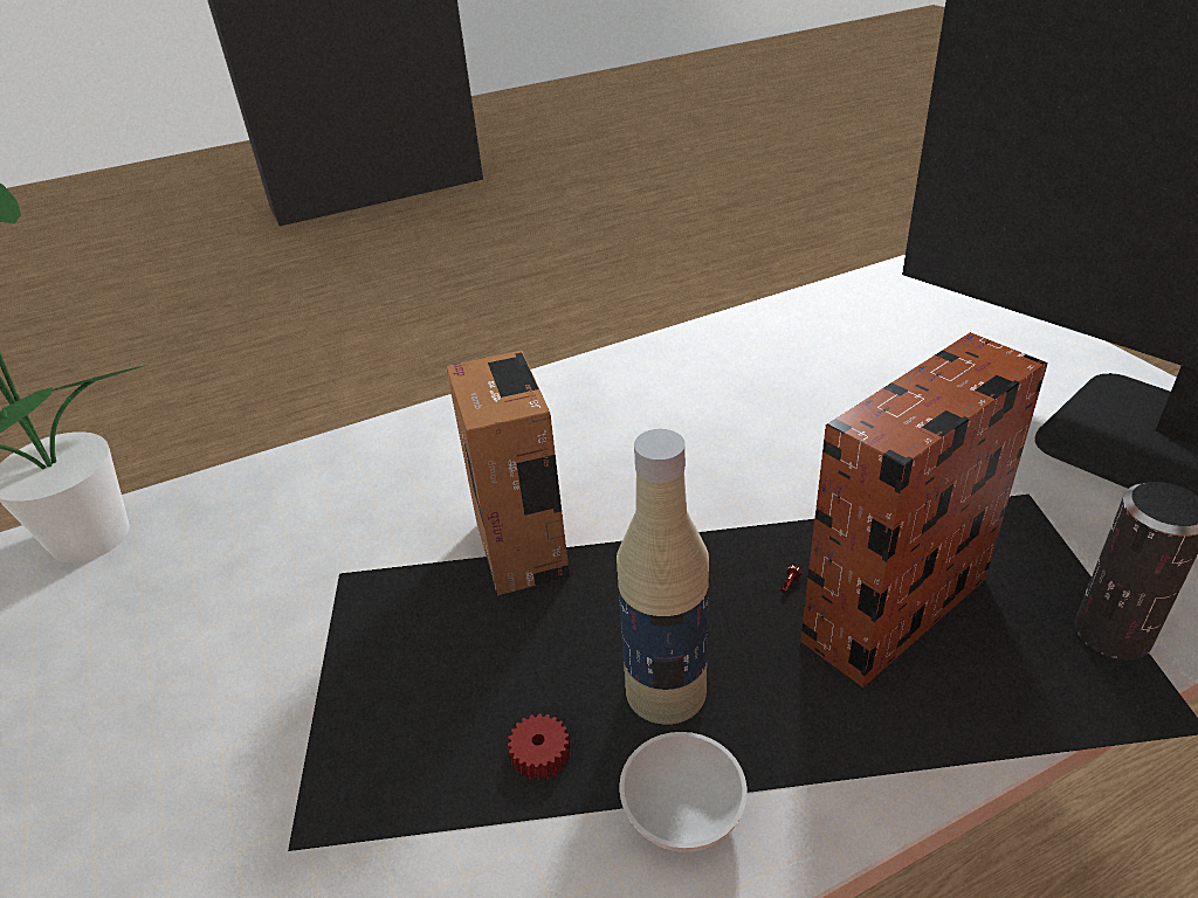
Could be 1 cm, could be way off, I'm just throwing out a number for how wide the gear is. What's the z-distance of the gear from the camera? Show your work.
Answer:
Real size ≈ 4.2 cm
Edge pixels: (508, 751), (569, 741)
Apparent size = √((569 - 508)² + (751 - 741)²) = 62 px
Focal length ≈ 890 px
Depth = focal length · real size / apparent size = 890 · 4.2 / 62 = 60.3 cm
